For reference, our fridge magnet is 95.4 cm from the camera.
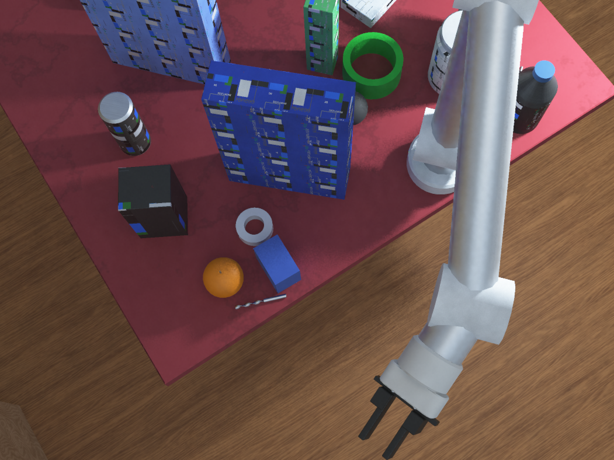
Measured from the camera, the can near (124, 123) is 117.8 cm away.
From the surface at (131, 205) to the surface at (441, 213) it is 128.7 cm.
